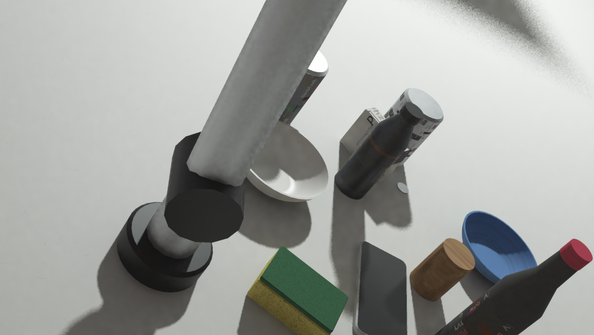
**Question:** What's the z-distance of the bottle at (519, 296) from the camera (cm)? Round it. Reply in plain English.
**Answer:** The depth of the bottle at (519, 296) is 80 cm.

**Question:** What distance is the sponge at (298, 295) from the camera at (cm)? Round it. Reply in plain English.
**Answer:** In camera coordinates, the sponge at (298, 295) has a depth of 78 cm.

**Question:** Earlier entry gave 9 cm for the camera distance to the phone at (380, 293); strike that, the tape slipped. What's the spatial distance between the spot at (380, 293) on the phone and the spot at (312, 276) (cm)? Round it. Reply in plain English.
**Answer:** Between the spot at (380, 293) on the phone and the spot at (312, 276), the distance is 13 cm.

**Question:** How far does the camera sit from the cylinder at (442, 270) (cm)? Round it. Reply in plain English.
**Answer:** The camera is separated from the cylinder at (442, 270) by 93 cm.

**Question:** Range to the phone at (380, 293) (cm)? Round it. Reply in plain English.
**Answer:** Relative to the camera, the phone at (380, 293) sits at a depth of 90 cm.

